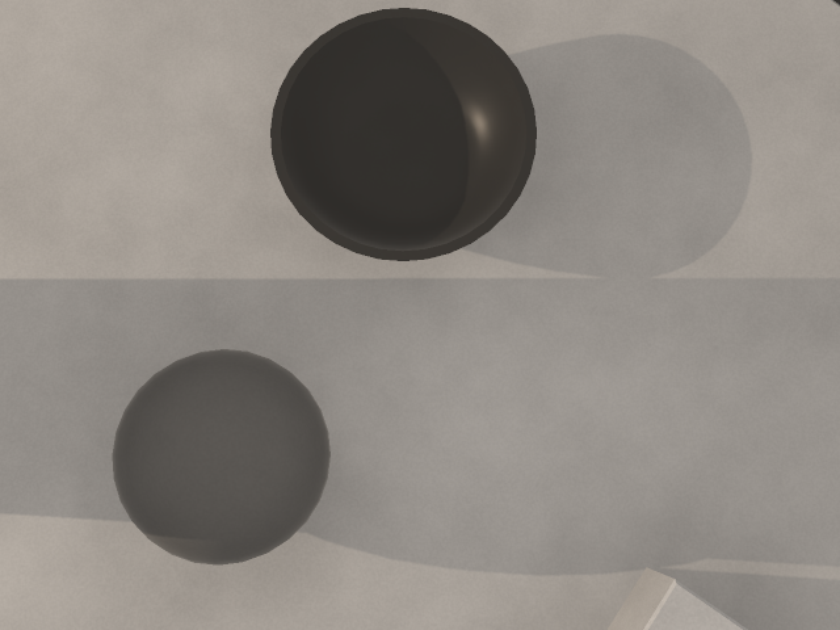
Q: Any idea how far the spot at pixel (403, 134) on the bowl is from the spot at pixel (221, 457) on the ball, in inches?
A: ~4.8 inches.
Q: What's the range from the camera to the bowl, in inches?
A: ~11.3 inches.
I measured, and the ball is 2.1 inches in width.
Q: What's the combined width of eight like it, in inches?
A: 16.8 inches.
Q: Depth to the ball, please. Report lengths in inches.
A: ~8.5 inches.
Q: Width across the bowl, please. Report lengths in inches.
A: ~3 inches.
